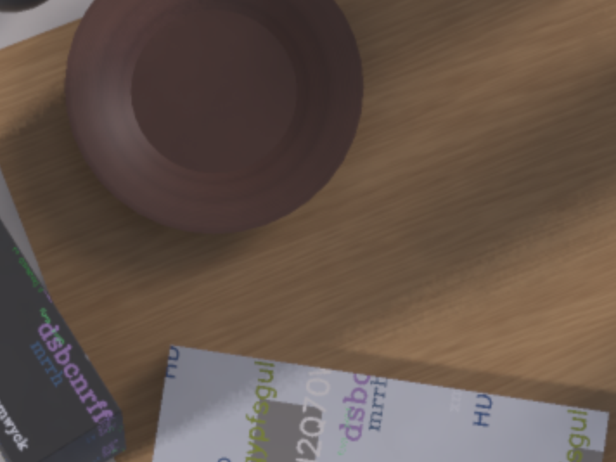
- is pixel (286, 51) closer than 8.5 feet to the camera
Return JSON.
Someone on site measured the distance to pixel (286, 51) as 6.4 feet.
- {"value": true}
